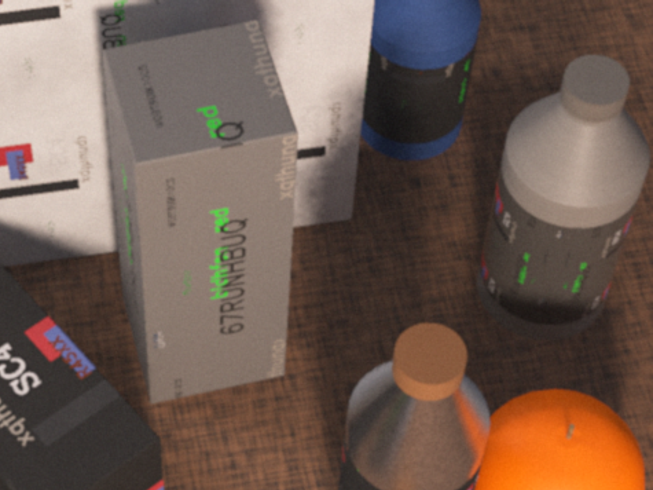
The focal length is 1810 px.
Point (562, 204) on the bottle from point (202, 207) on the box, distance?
Around 180 mm
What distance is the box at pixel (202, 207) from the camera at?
Around 805 mm
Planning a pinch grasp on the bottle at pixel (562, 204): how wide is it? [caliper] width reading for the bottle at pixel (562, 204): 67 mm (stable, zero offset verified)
67 mm
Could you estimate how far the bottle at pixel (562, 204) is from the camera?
Around 857 mm
